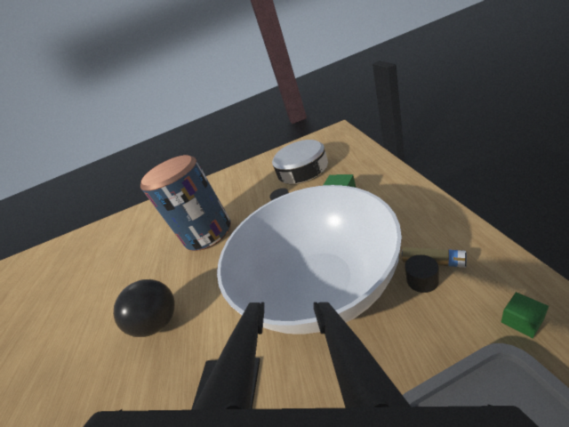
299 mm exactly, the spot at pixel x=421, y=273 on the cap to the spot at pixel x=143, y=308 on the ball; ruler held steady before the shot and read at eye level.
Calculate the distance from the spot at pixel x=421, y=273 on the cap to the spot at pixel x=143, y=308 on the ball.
299 mm

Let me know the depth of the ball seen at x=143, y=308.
323 mm

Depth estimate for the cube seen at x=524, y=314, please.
224 mm

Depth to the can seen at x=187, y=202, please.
411 mm

